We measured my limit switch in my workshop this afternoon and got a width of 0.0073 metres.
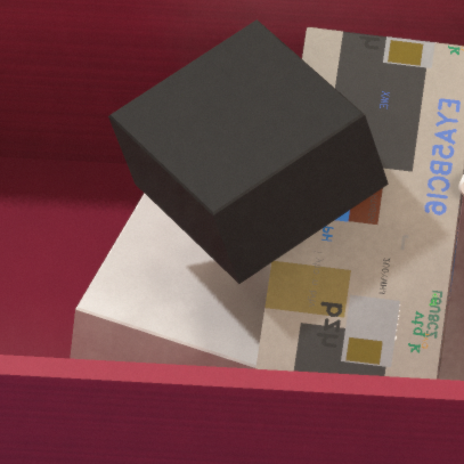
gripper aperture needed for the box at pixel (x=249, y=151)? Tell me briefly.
Close to 0.08 metres.
